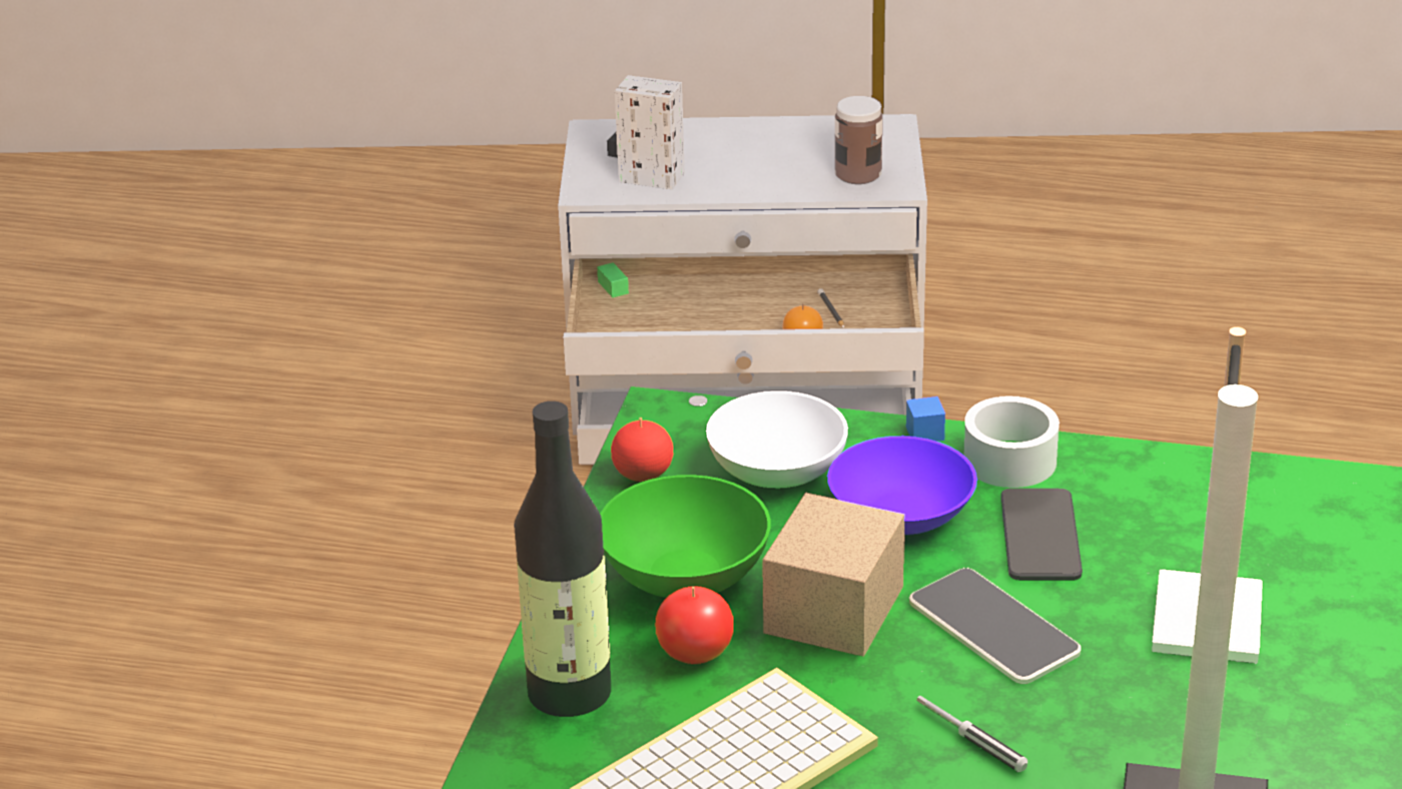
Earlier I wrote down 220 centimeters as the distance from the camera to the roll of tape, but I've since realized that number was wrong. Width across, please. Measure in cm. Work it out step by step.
Distance from the camera ≈ 251.4 cm
Edge pixels: (964, 442), (1057, 442)
Apparent span = 1057 - 964 = 93 px
Focal length ≈ 2520 px
True span = distance from the camera × apparent span / focal length = 251.4 × 93 / 2520 = 9.3 cm
